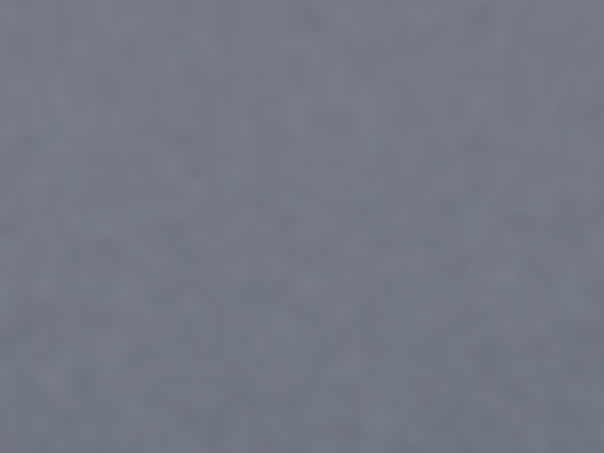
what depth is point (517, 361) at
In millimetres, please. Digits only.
434
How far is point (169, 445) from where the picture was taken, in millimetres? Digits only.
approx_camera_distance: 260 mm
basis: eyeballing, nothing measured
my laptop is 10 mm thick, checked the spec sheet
436
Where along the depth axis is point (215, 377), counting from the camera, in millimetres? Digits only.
427
